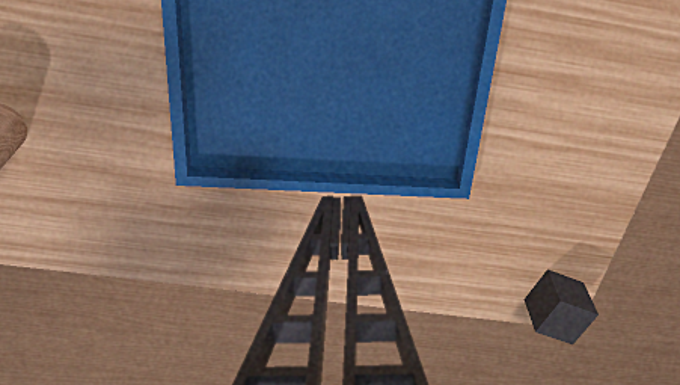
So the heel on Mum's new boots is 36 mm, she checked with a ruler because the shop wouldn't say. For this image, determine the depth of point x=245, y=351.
1761 mm.
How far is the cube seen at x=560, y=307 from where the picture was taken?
354 mm.
